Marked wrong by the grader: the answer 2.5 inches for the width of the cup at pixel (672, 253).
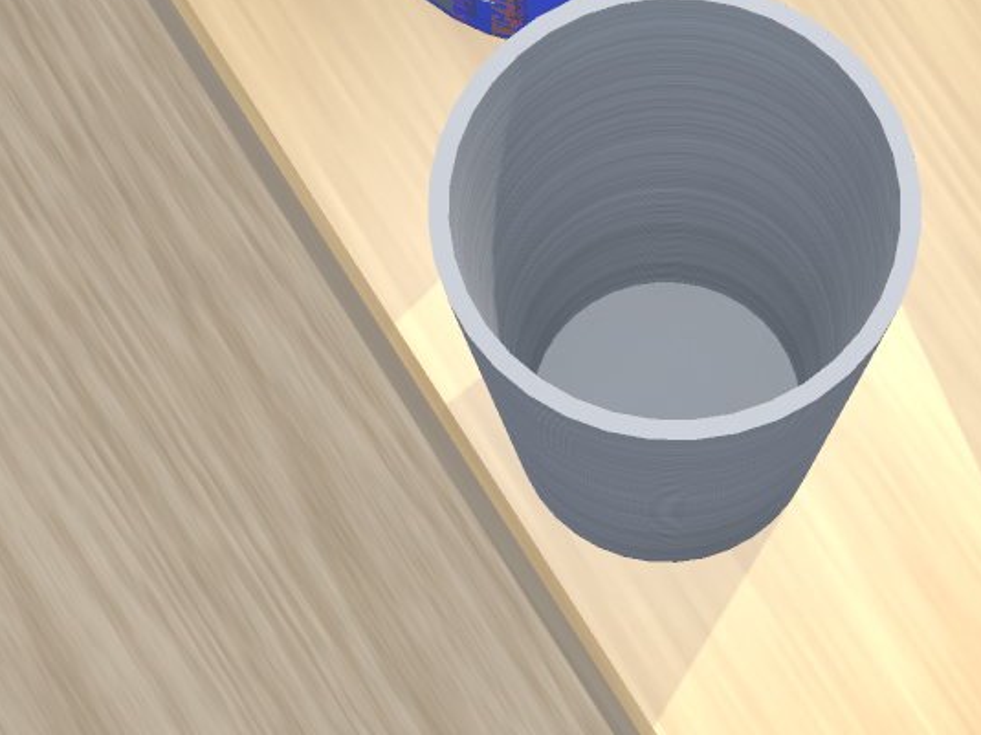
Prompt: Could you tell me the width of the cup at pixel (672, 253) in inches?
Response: 2.8

